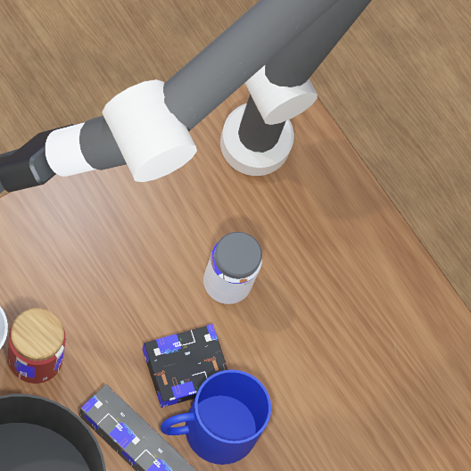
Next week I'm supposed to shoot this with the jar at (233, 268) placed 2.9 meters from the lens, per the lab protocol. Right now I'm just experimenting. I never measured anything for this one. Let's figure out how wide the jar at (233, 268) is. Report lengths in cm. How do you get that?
Distance from the camera ≈ 214.2 cm
Edges: (210, 257), (255, 278)
Size in the image = √((255 − 210)² + (278 − 257)²) = 50 px
Focal length ≈ 1790 px
Physical size = distance from the camera × size in the image ÷ focal length = 214.2 × 50 ÷ 1790 = 6.0 cm
